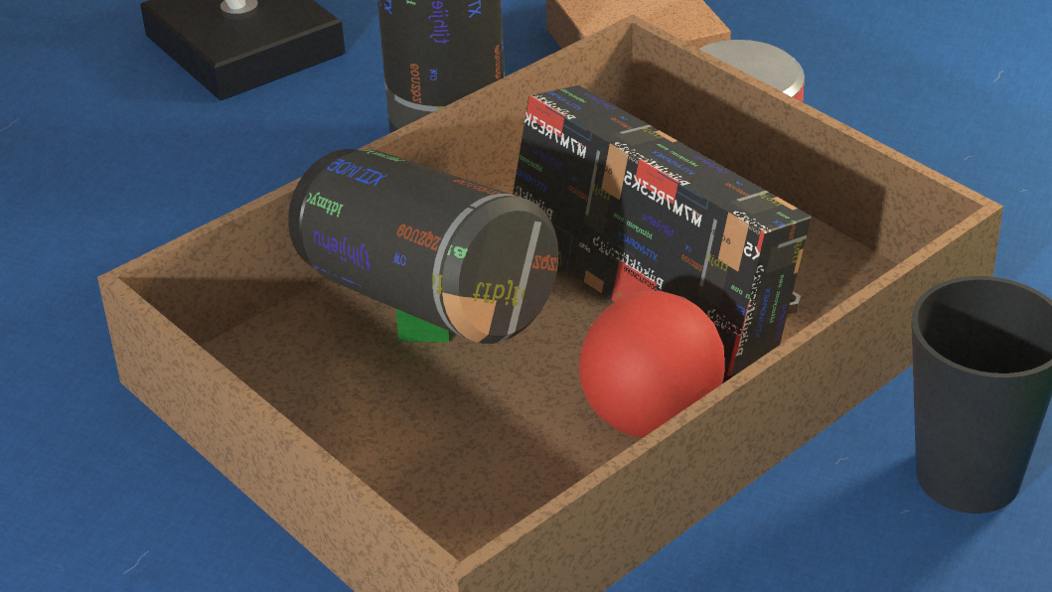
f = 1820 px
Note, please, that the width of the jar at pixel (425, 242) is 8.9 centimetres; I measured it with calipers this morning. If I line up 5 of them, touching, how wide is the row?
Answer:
44.5 centimetres
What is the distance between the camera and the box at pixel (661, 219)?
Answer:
About 119.5 centimetres
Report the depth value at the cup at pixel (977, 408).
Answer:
About 104 centimetres
